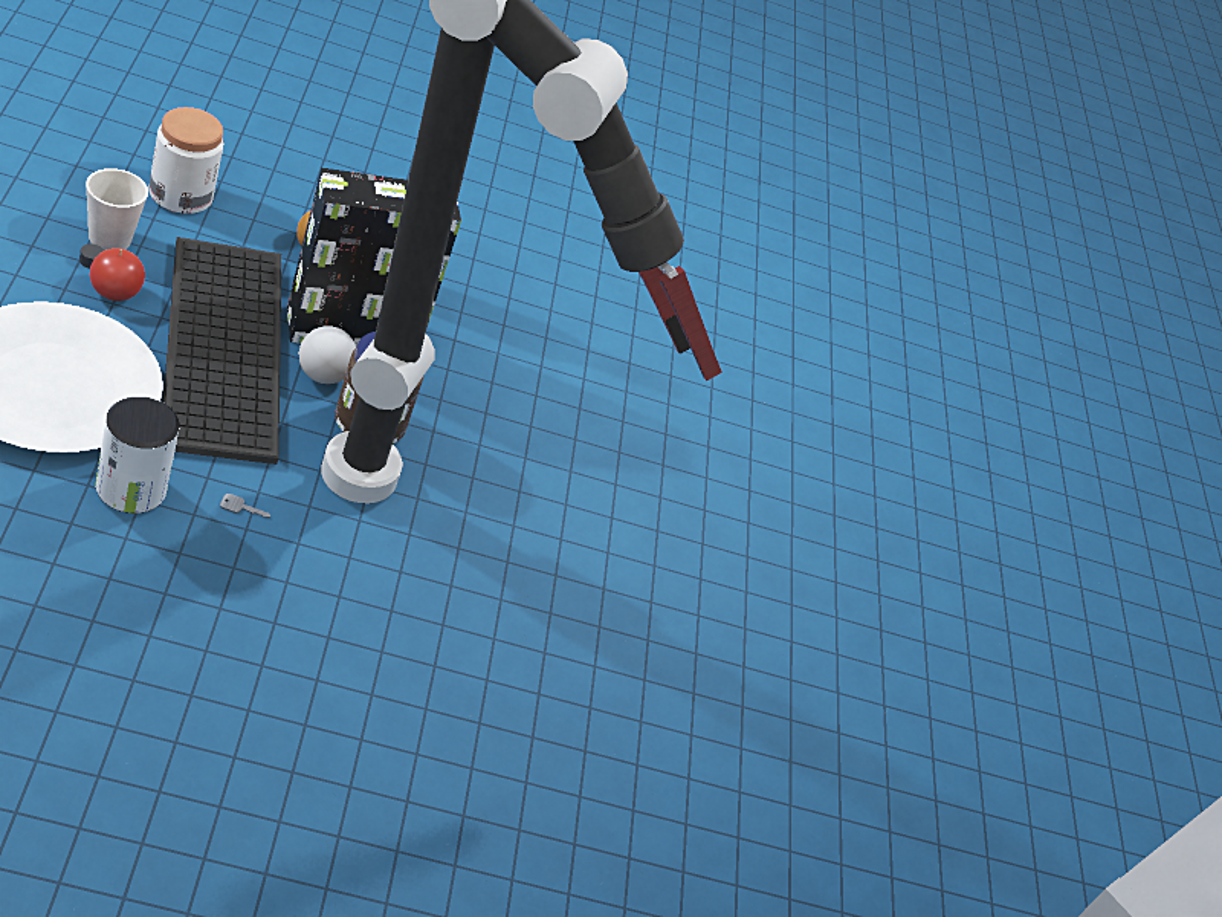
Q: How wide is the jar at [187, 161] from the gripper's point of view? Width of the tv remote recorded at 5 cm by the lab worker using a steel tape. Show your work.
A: Distance from the camera ≈ 213.3 cm
Edges: (155, 155), (218, 166)
Apparent size = √((218 - 155)² + (166 - 155)²) = 64 px
Focal length ≈ 1710 px
True size = distance from the camera × apparent size / focal length = 213.3 × 64 / 1710 = 8.0 cm
